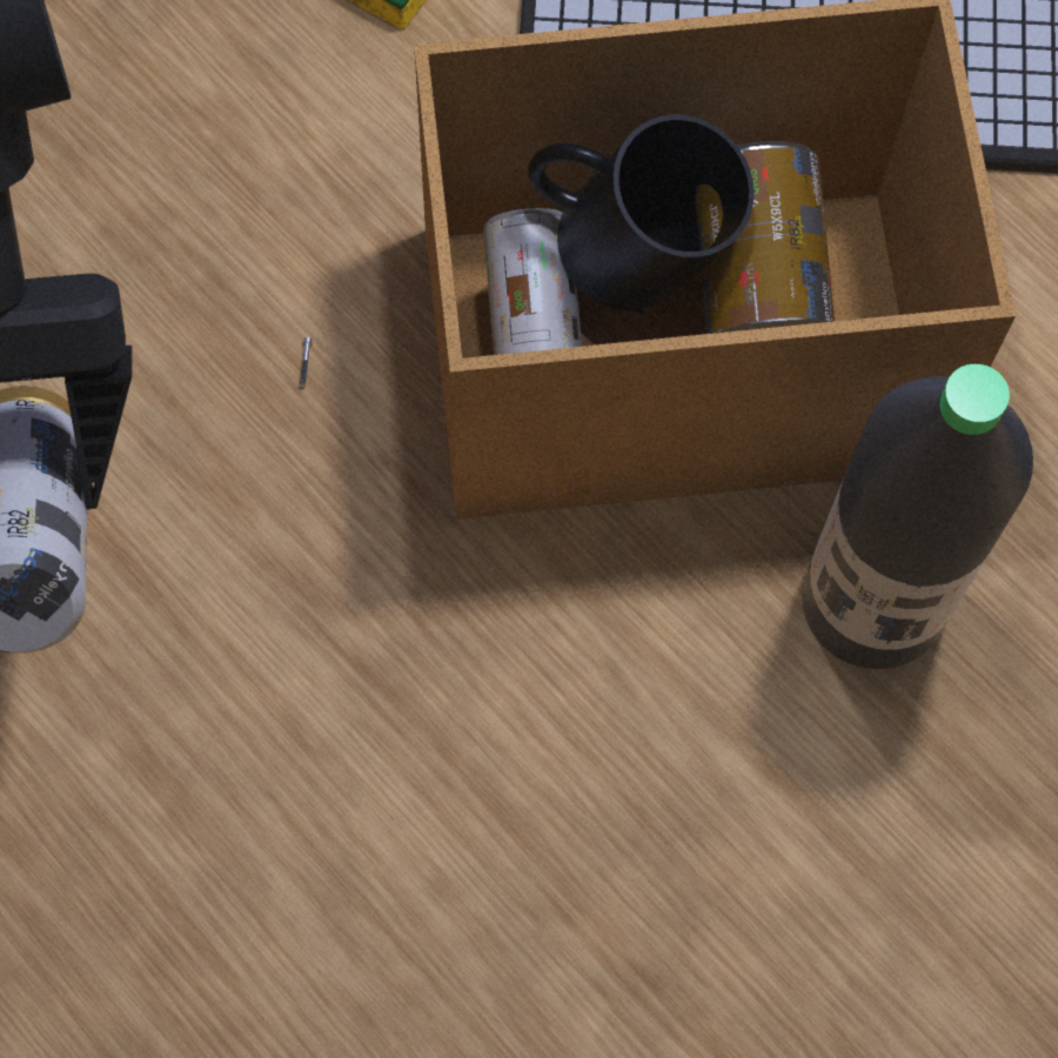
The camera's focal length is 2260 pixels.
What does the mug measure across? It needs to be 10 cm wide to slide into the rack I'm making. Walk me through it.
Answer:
Distance from the camera ≈ 128.0 cm
Endpoints: (626, 139), (682, 284)
Size in pixels = √((682 - 626)² + (284 - 139)²) = 155 px
Physical size = distance from the camera × size in pixels / focal length = 128.0 × 155 / 2260 = 8.8 cm
